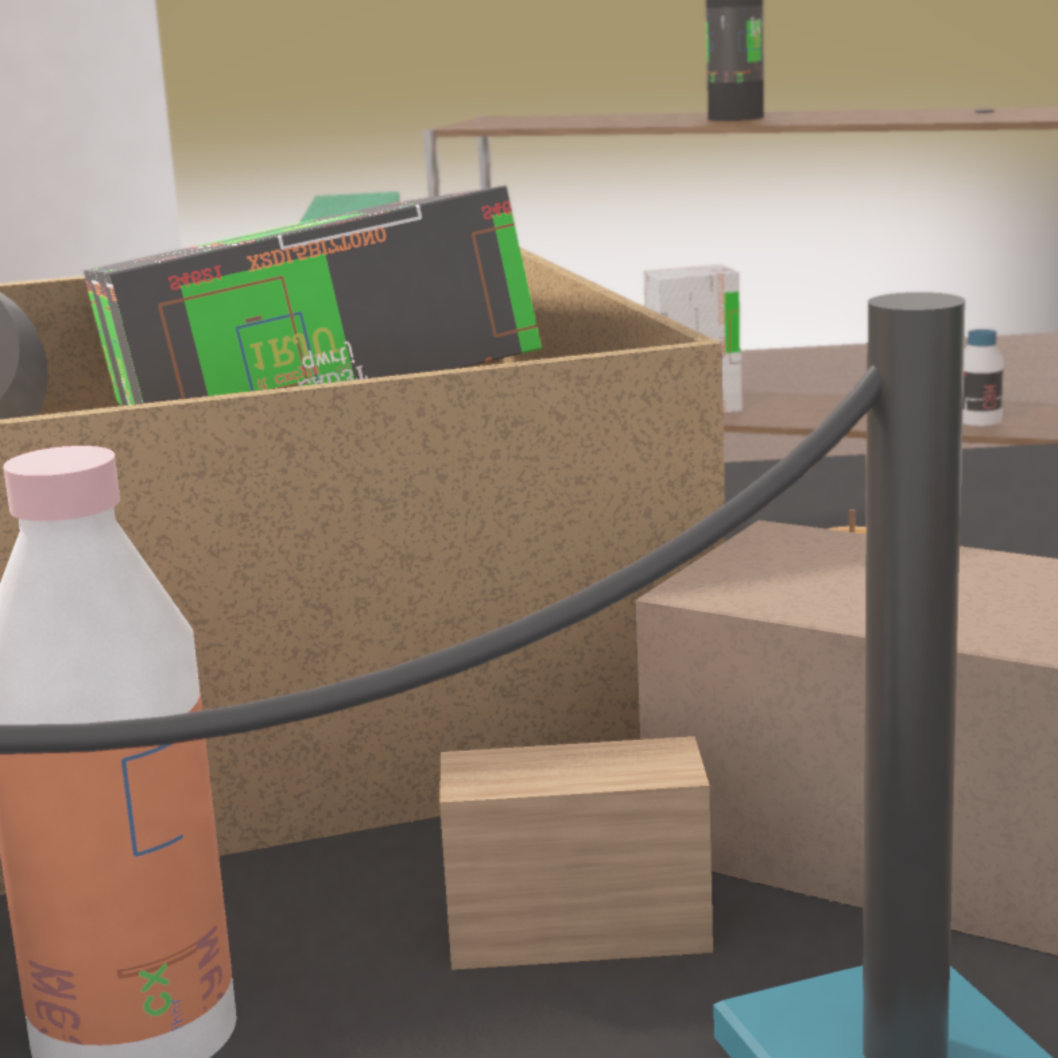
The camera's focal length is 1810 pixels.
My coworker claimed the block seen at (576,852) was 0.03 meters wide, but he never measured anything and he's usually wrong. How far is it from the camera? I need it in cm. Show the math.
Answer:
Real size ≈ 8.4 cm
Endpoints: (443, 861), (710, 843)
Size in the image = sqrt((710 - 443)^2 + (861 - 843)^2) = 268 px
Distance = focal length * real size / size in the image = 1810 * 8.4 / 268 = 56.7 cm
